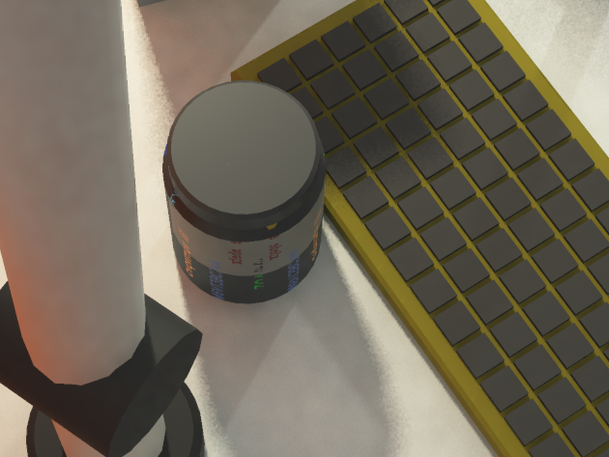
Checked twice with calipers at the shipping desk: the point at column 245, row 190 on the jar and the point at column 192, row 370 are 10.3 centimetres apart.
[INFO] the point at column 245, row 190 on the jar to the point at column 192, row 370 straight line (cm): 10.3
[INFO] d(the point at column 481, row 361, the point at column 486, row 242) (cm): 5.1
